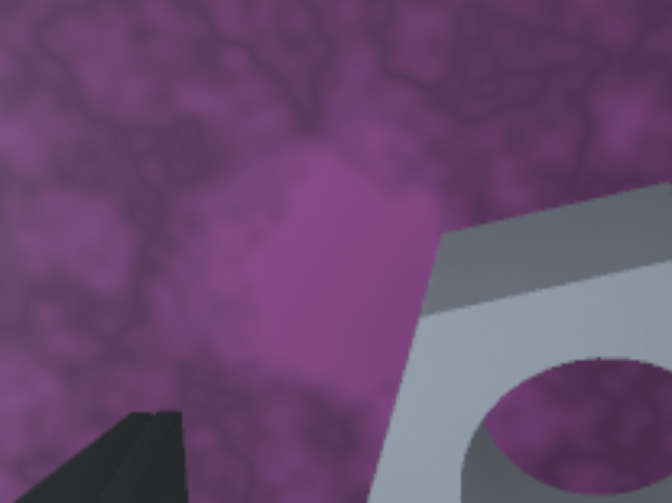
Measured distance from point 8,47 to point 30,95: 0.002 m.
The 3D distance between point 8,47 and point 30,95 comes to 0.002 m.
